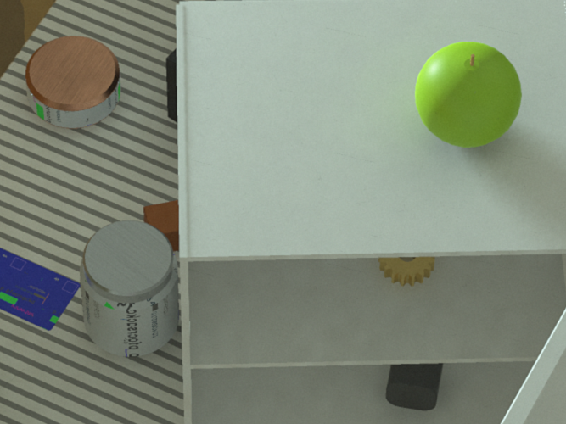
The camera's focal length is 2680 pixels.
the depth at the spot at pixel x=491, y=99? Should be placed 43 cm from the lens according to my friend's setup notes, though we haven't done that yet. ~183 cm
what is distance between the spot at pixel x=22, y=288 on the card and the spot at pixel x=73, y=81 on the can ~20 cm
